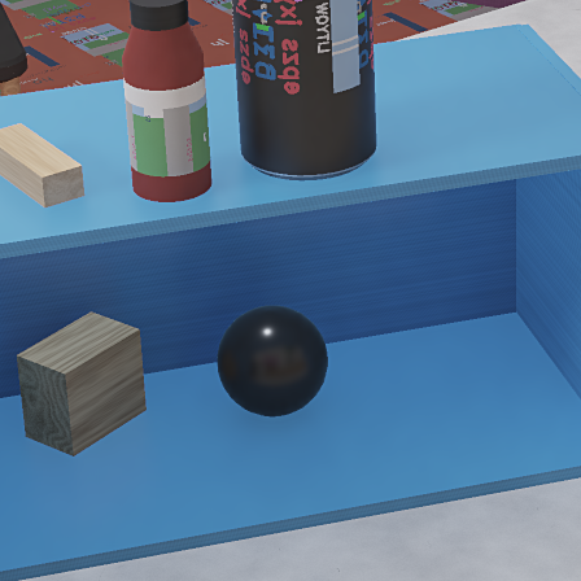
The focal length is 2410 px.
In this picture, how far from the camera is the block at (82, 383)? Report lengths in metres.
1.41 metres.
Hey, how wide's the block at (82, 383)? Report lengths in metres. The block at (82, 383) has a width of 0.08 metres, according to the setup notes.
0.08 metres.
